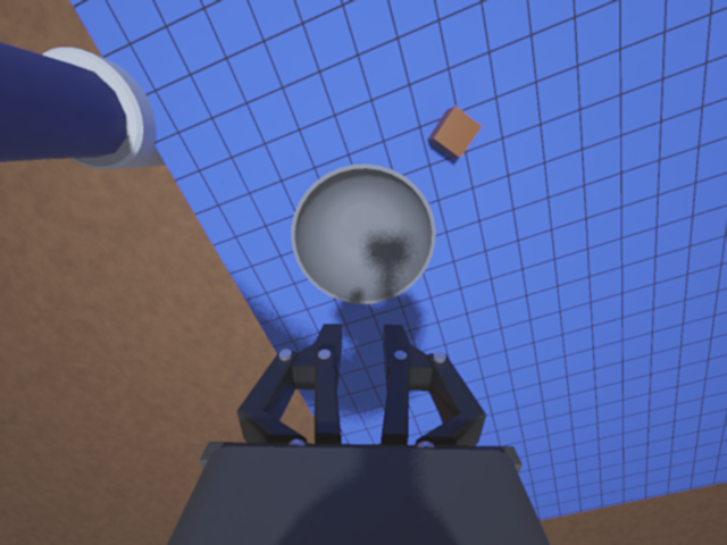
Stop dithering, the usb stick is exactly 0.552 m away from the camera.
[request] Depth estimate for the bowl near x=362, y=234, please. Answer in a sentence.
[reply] Relative to the camera, the bowl near x=362, y=234 sits at a depth of 0.298 m.
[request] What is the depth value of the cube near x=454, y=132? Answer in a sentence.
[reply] The camera depth at the cube near x=454, y=132 is 0.239 m.
